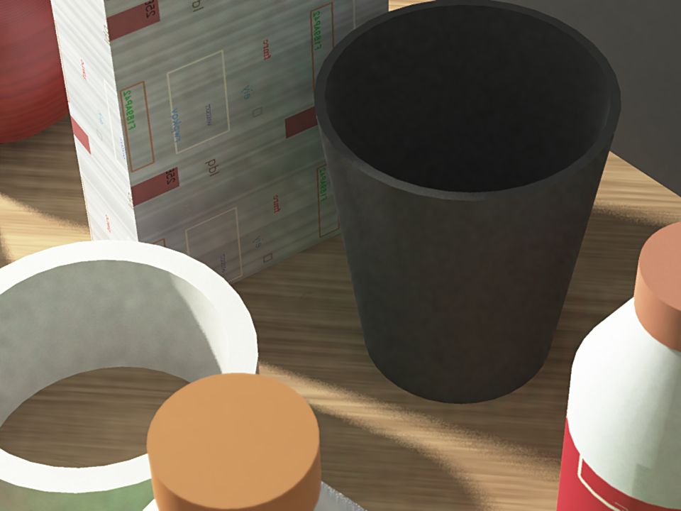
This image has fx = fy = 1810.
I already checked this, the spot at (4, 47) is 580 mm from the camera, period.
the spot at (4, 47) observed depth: 580 mm
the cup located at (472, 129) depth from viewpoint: 550 mm
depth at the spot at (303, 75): 540 mm
